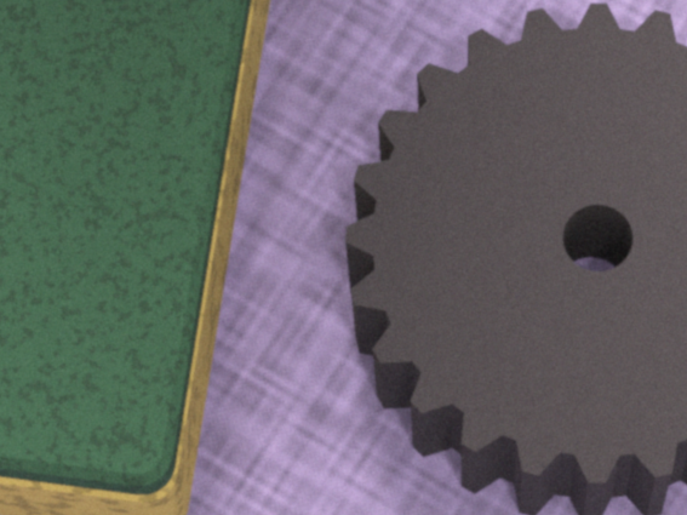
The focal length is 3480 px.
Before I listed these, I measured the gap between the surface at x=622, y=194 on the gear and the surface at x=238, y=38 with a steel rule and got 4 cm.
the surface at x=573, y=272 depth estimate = 33 cm.
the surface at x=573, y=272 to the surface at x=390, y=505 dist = 3 cm.
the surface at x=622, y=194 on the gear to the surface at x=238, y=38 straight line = 4 cm.
